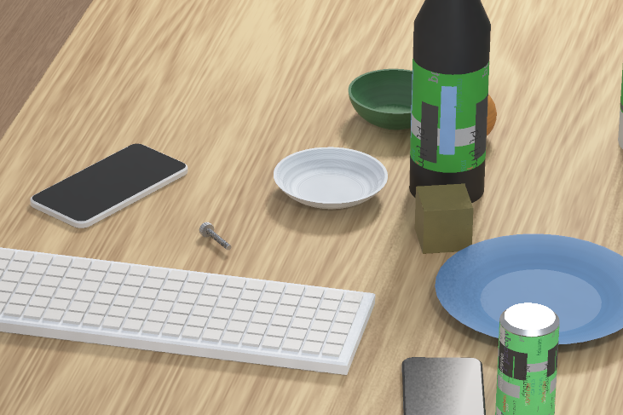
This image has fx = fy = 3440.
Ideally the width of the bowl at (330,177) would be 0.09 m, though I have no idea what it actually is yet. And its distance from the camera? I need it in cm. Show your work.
True size ≈ 11.4 cm
Edge pixels: (274, 178), (387, 178)
Size in the image = 387 − 274 = 113 px
Depth = focal length × true size ÷ size in the image = 3440 × 11.4 ÷ 113 = 347.0 cm
